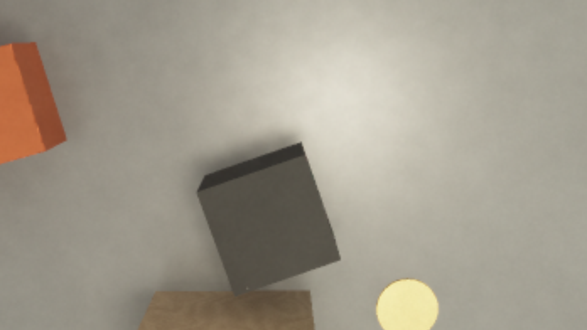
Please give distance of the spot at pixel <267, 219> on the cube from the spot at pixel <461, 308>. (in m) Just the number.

0.1

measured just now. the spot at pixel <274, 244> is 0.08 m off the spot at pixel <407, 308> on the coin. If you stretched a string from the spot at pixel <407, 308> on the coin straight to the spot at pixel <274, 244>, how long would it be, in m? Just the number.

0.08

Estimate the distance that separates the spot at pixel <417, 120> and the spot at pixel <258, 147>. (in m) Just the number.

0.07

